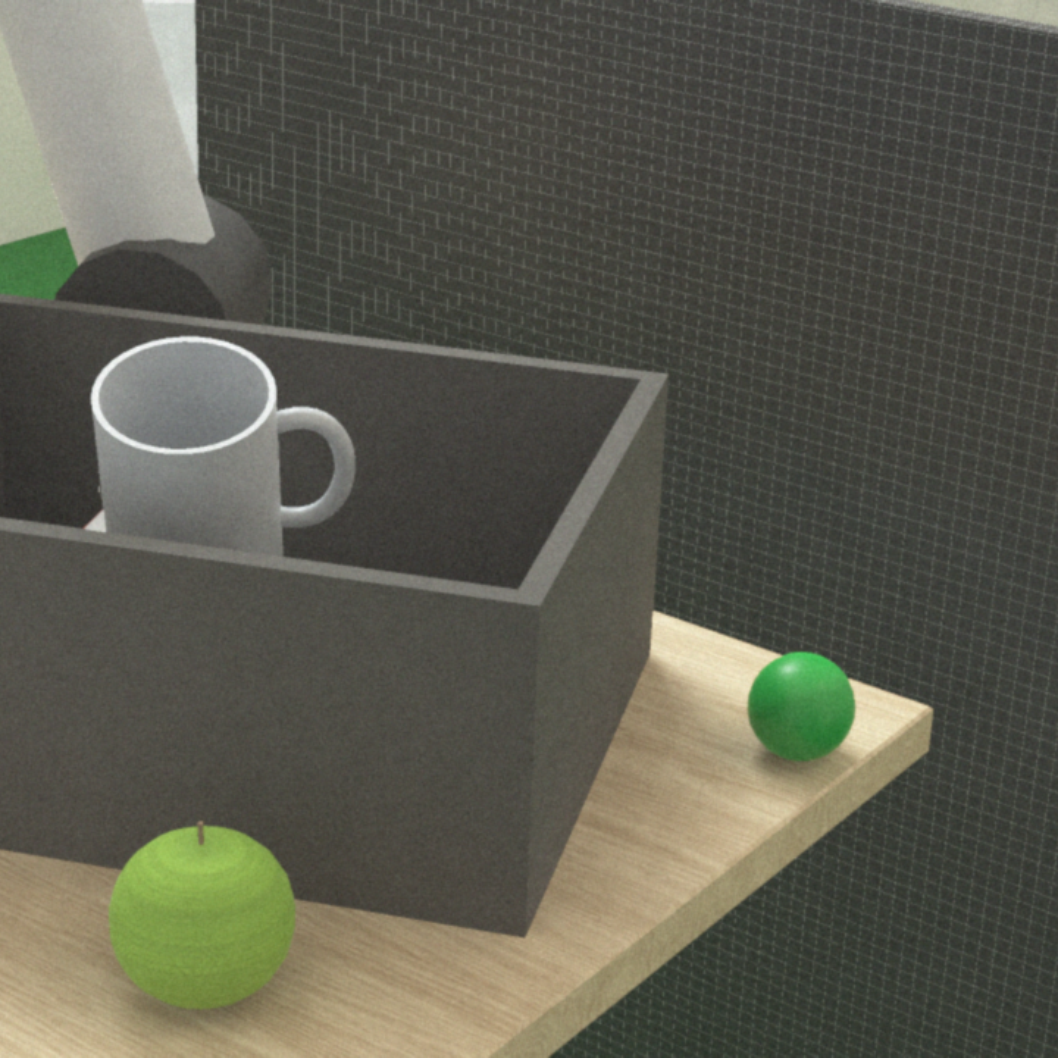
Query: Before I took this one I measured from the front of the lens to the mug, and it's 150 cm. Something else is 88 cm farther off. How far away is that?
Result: 238 cm
